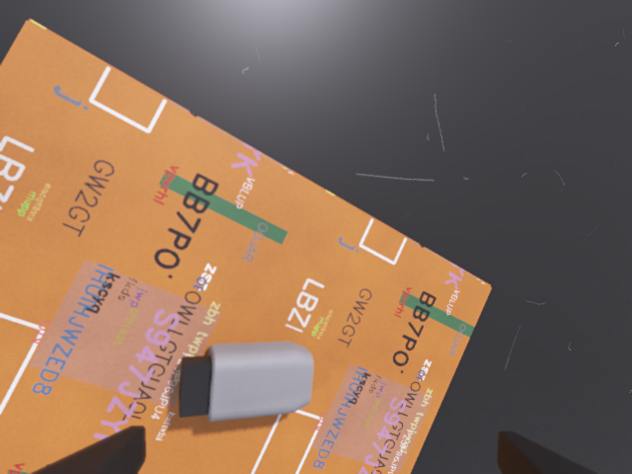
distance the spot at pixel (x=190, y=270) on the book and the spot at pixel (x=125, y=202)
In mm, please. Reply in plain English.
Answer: The segment joining the spot at pixel (x=190, y=270) on the book and the spot at pixel (x=125, y=202) has a length of 29 mm.
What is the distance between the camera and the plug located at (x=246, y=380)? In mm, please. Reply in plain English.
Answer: The plug located at (x=246, y=380) has a depth from the camera of 126 mm.
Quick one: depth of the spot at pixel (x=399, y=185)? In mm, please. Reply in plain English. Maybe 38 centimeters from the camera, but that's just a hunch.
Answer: Along the camera's viewing axis, the spot at pixel (x=399, y=185) is 180 mm out.
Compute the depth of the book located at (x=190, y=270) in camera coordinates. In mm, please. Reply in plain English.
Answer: The camera is separated from the book located at (x=190, y=270) by 133 mm.
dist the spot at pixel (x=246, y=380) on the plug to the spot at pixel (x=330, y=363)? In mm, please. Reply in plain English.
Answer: As the crow flies, the spot at pixel (x=246, y=380) on the plug to the spot at pixel (x=330, y=363) is 40 mm.
